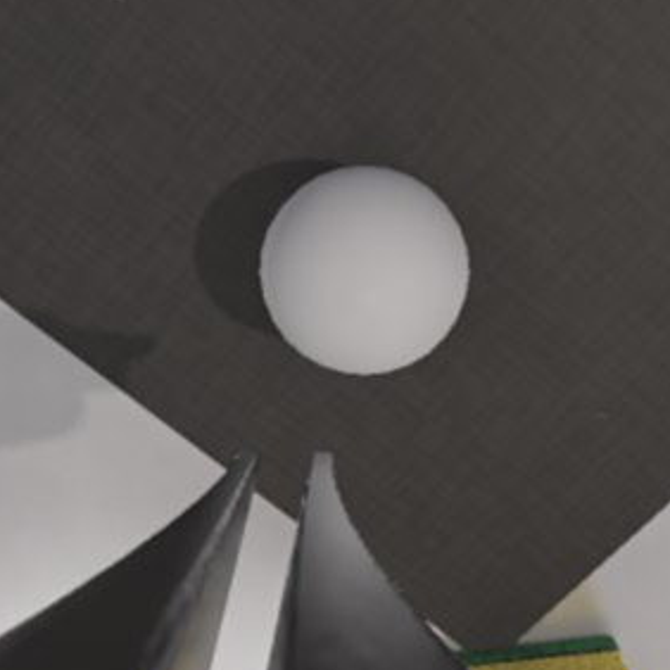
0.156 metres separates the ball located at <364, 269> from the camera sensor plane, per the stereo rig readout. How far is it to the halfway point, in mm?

78 mm

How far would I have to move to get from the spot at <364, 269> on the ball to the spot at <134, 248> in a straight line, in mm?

85 mm

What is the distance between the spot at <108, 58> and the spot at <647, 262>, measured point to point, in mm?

162 mm

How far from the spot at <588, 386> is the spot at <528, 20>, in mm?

108 mm

